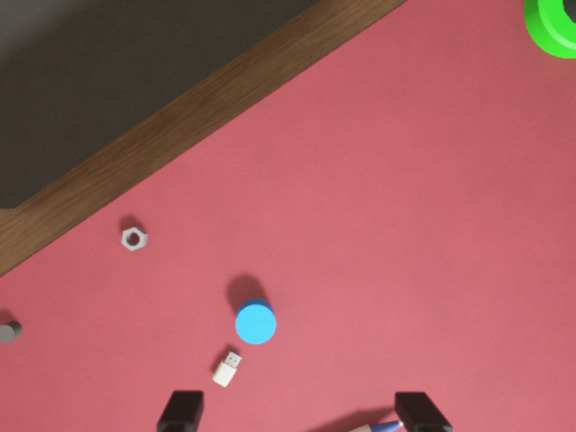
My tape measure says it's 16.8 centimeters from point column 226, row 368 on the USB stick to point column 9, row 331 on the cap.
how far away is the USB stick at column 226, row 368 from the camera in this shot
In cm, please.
28.3 centimeters

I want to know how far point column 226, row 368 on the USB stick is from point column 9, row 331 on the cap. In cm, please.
16.8 centimeters

